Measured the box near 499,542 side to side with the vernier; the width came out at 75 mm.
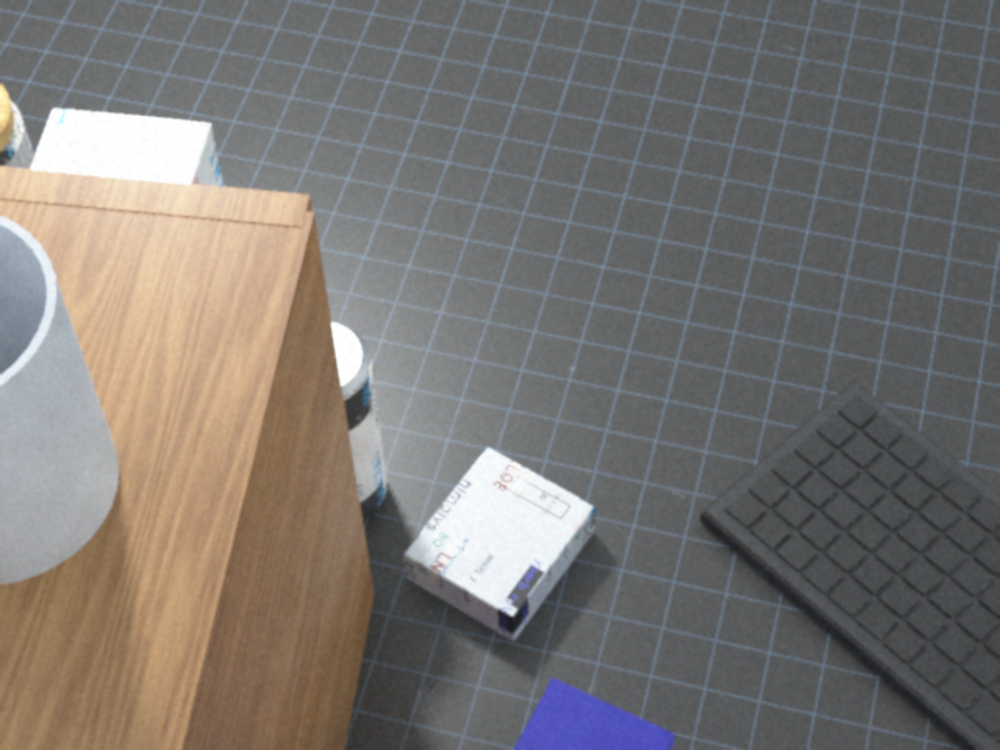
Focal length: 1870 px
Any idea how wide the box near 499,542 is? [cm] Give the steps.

Actual size ≈ 7.5 cm (given)
There's nothing to calculate: the width is 7.5 cm.
